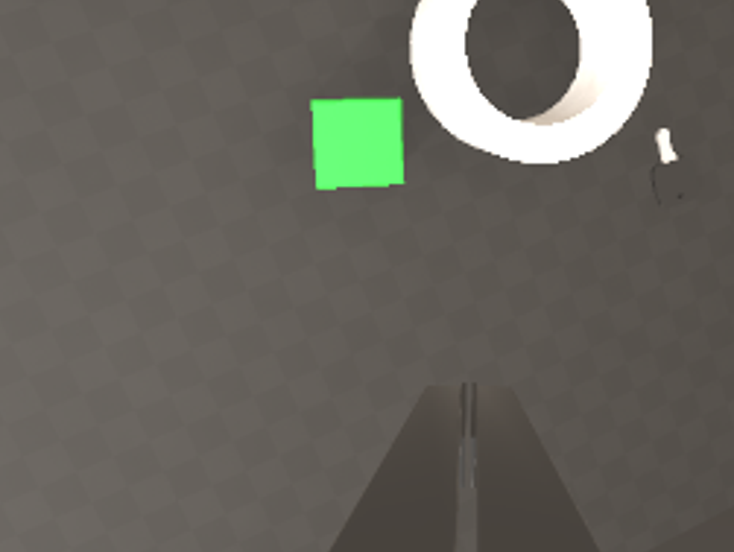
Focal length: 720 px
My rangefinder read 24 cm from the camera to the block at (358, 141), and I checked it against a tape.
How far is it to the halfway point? 12 cm
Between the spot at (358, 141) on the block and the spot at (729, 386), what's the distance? approximately 20.4 cm
